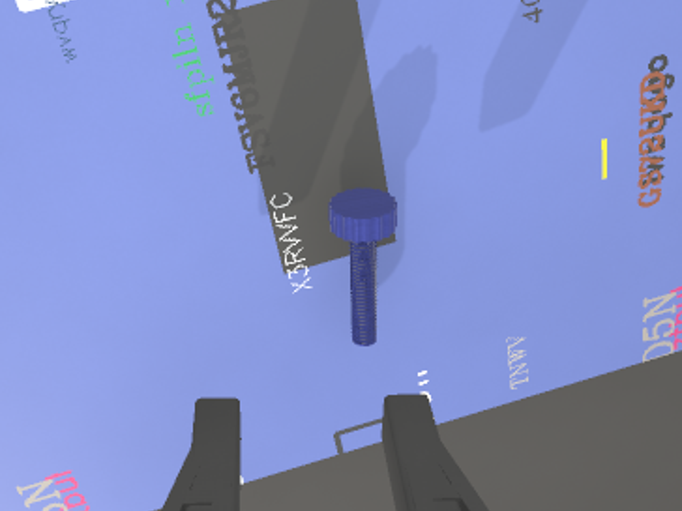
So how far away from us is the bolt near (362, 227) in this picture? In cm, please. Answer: 17.1 centimetres
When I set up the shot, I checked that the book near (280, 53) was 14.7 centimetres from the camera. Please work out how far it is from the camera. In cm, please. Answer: 14.7 centimetres
